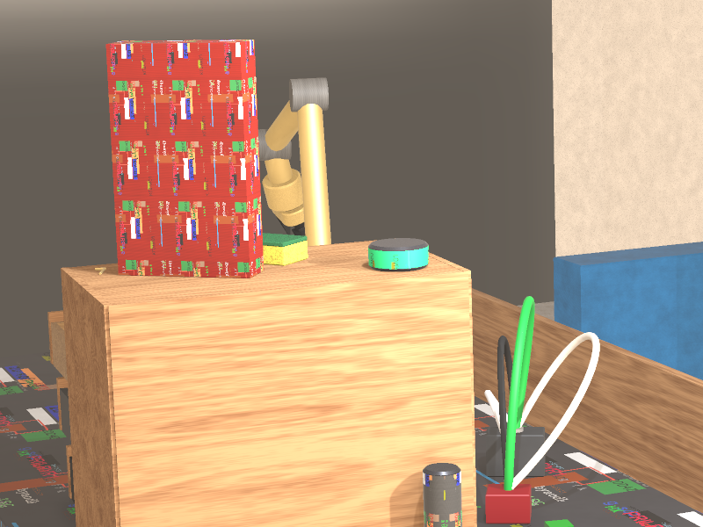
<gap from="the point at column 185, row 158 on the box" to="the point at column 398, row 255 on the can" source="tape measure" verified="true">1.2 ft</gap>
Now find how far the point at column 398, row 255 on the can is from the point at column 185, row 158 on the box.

1.2 ft

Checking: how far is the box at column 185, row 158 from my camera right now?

around 10.5 ft

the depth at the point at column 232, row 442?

around 10.2 ft

